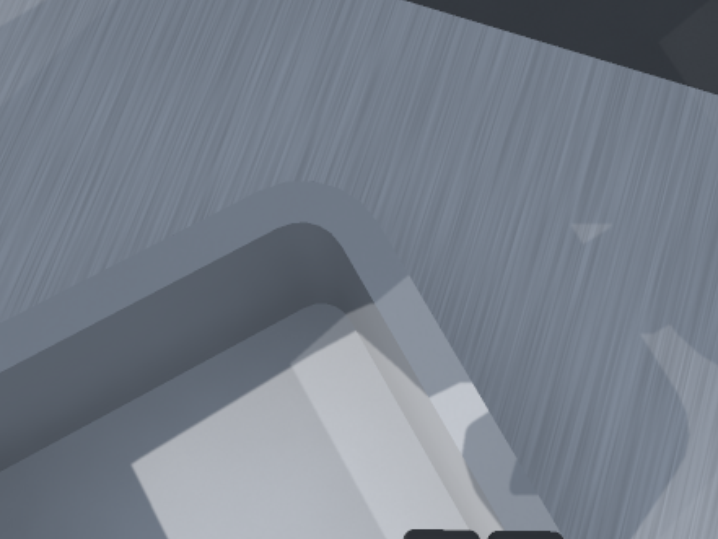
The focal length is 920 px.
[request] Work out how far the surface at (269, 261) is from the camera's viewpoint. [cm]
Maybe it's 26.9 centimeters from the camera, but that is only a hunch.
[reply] 17.9 centimeters.
